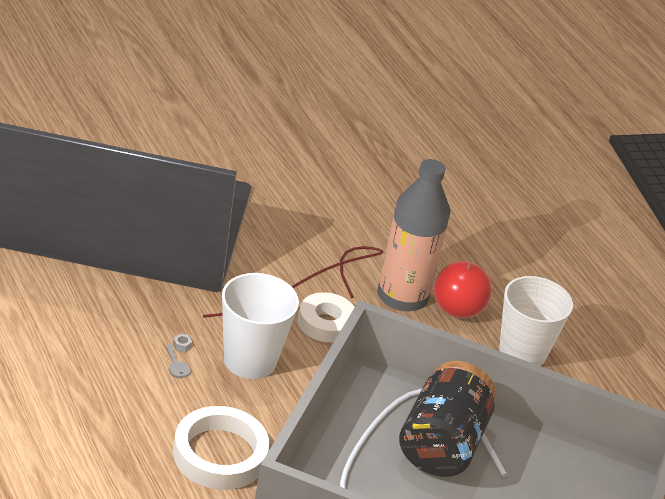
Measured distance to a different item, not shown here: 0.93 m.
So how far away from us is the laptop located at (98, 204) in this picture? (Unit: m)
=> 2.02 m
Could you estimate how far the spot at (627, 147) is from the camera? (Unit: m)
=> 2.45 m
